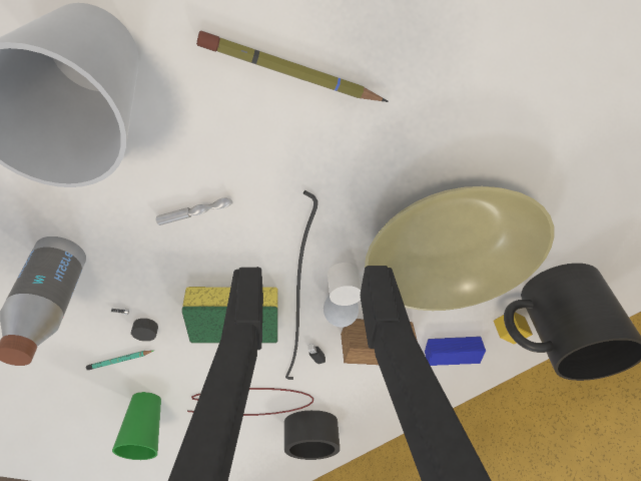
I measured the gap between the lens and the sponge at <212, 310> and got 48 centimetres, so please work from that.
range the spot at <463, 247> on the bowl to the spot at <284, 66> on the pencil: 26.6 centimetres
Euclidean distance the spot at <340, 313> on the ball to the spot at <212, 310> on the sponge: 13.8 centimetres
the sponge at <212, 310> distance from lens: 48 centimetres
